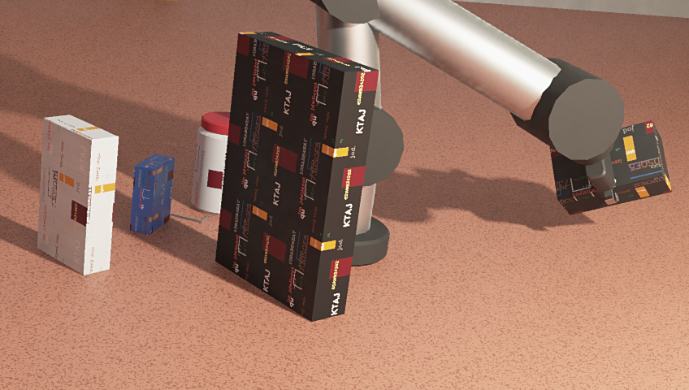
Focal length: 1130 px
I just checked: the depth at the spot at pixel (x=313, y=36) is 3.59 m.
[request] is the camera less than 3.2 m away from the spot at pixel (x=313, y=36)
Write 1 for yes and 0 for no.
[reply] 0
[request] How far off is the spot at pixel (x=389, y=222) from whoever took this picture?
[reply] 1.98 m
